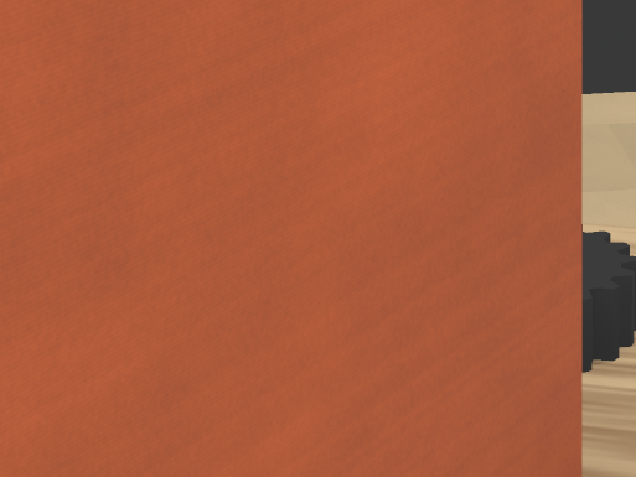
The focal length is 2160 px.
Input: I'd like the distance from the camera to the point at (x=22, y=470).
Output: About 238 millimetres.
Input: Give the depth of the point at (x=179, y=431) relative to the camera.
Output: About 261 millimetres.
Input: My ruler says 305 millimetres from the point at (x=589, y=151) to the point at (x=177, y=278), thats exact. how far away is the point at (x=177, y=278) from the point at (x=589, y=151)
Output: 305 millimetres.
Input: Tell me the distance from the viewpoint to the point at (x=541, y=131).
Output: About 324 millimetres.
